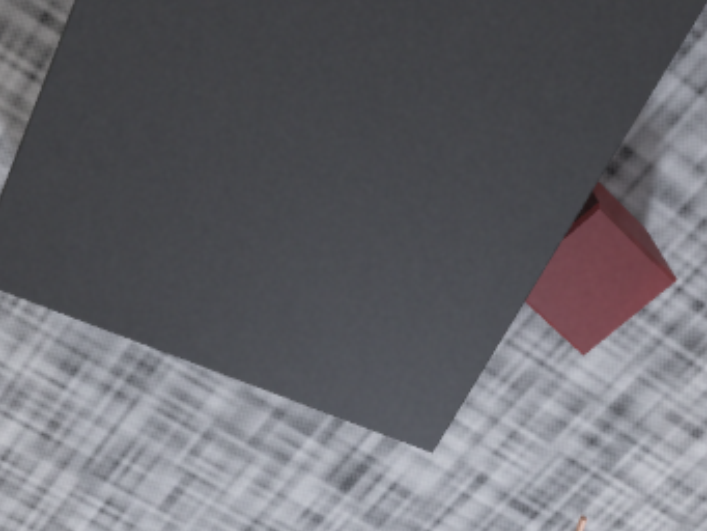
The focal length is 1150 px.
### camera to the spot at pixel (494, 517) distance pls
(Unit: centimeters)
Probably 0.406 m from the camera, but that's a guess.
44.7

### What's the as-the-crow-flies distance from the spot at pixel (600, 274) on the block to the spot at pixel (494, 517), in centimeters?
13.3

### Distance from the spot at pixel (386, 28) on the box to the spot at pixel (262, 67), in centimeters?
3.3

